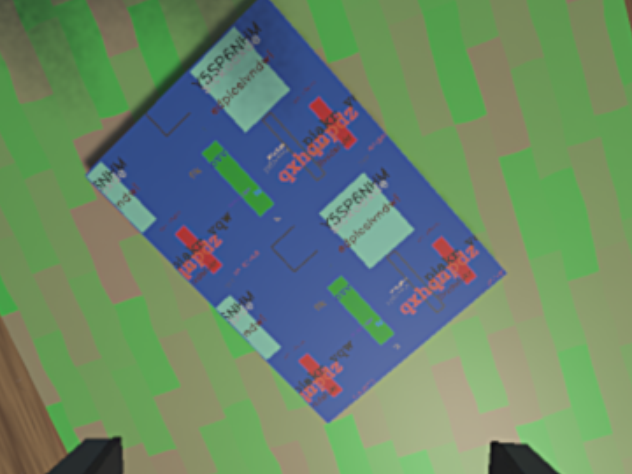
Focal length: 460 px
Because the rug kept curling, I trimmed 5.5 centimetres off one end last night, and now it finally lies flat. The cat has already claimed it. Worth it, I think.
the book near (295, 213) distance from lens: 25 centimetres
